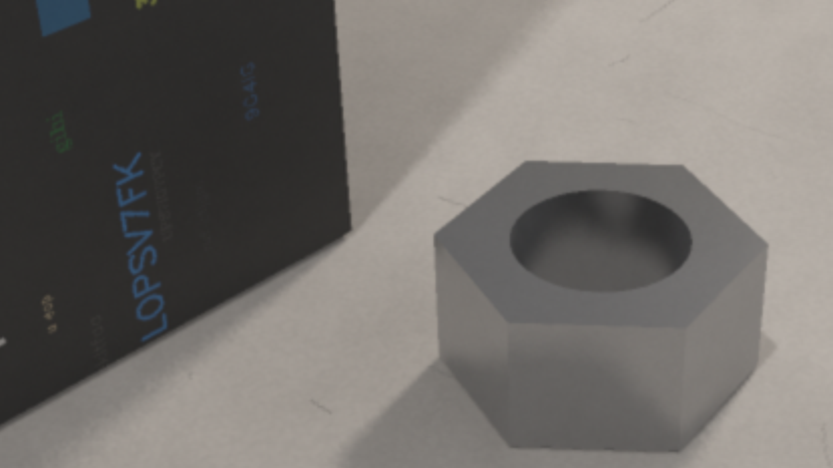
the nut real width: 3.6 cm
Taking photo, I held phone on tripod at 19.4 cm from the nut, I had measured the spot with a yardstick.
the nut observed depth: 19.4 cm
